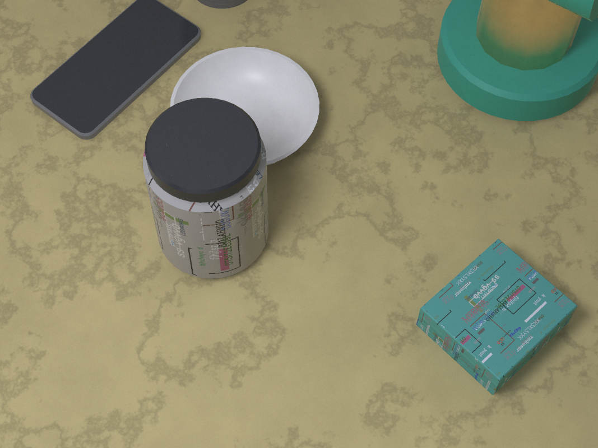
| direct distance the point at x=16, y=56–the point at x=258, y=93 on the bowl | 8.4 in. |
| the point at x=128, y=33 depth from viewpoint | 36.1 in. |
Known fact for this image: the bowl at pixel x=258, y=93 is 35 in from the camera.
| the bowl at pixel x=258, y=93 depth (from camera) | 35 in. |
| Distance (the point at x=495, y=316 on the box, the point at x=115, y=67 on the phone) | 15 in. |
